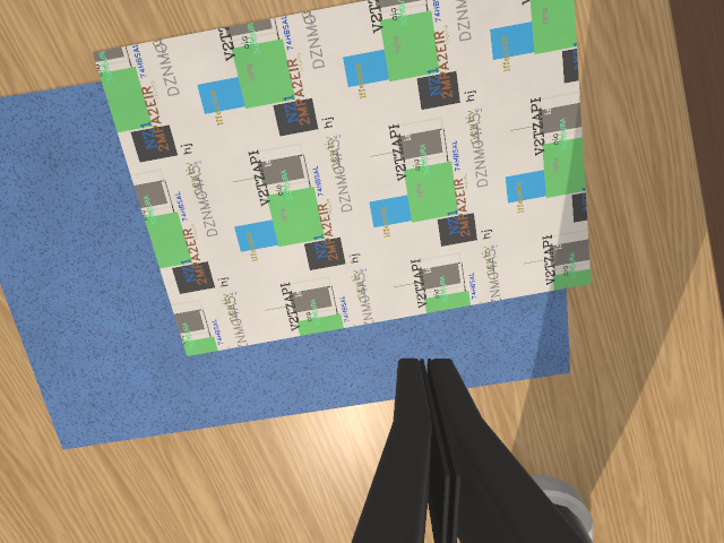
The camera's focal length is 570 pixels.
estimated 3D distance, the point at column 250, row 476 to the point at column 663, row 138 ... 39.1 centimetres.
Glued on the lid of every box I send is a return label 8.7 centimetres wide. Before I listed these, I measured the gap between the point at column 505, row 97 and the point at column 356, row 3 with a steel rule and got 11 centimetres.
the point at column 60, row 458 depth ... 44.7 centimetres.
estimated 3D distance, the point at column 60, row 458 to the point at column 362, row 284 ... 27.3 centimetres.
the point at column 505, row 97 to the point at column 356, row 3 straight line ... 11 centimetres.
